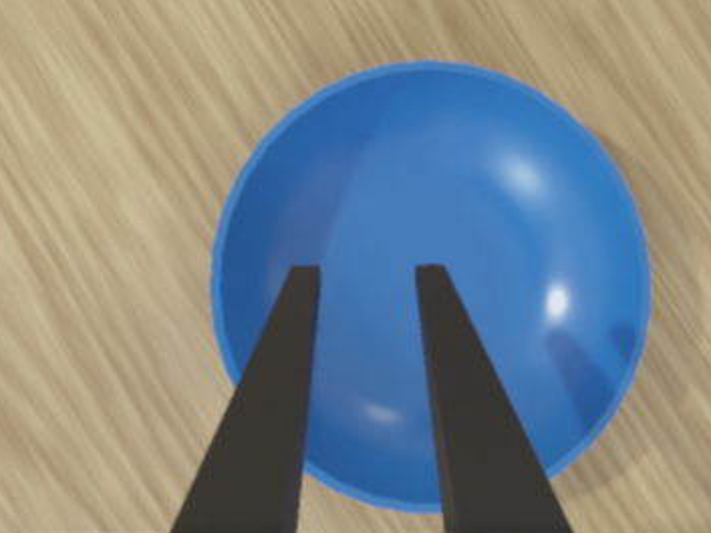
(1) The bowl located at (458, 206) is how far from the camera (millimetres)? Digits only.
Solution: 251
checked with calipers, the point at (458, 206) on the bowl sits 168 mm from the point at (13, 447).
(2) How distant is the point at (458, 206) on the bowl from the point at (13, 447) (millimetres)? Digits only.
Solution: 168
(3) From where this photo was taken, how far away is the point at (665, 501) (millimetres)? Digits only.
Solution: 263
